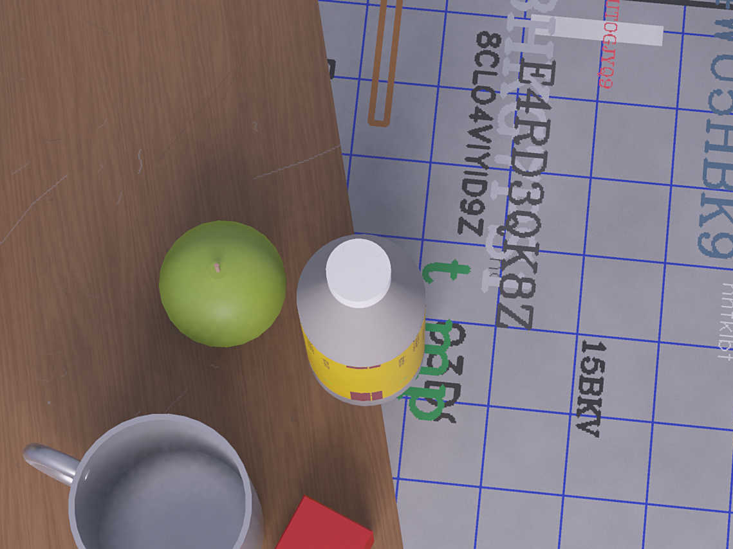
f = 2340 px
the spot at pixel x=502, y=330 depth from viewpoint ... 126 cm
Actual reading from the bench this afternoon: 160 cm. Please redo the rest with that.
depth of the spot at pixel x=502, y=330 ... 160 cm
